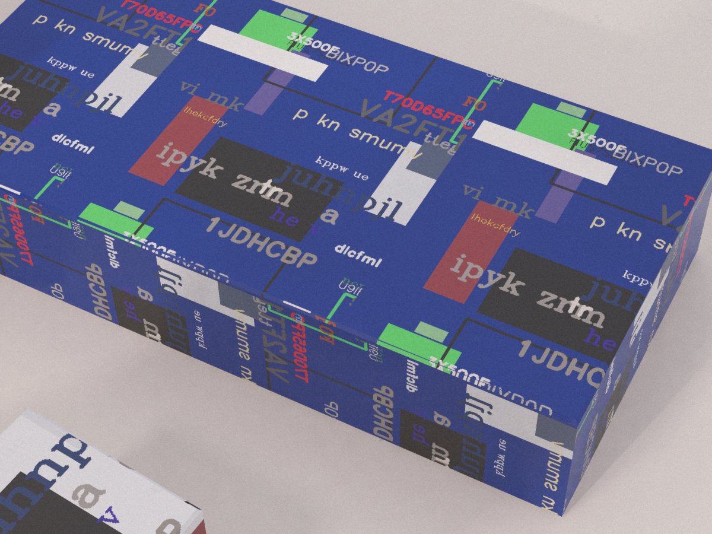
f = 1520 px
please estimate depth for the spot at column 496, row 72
~44.6 centimeters.
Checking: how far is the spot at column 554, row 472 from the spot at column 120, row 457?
~10.2 centimeters.
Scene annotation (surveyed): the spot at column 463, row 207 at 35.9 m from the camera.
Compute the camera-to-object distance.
It looks closer to 35.9 centimeters, so I'd double-check that 35.9 m.
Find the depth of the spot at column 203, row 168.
~36.9 centimeters.
